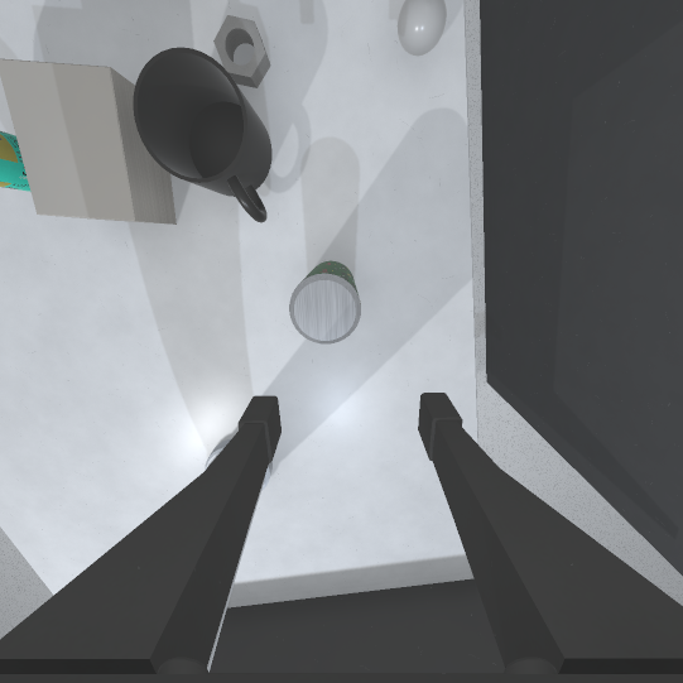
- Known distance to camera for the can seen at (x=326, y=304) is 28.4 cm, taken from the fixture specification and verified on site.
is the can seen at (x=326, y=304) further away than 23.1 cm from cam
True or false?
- True.
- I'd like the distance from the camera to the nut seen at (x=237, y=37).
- 34.9 cm.
